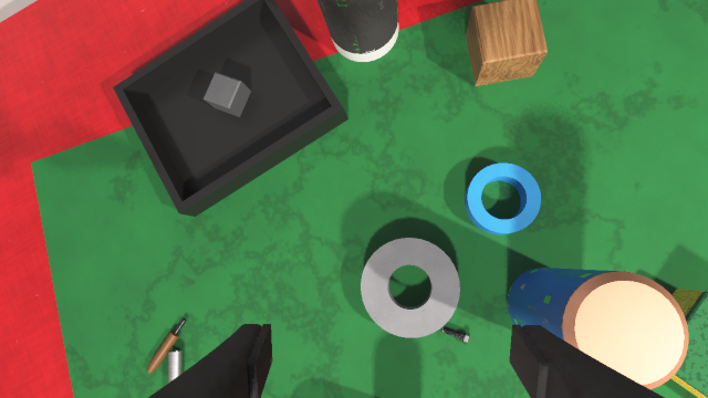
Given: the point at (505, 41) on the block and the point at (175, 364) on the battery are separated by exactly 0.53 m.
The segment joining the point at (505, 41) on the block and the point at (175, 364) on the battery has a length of 0.53 m.
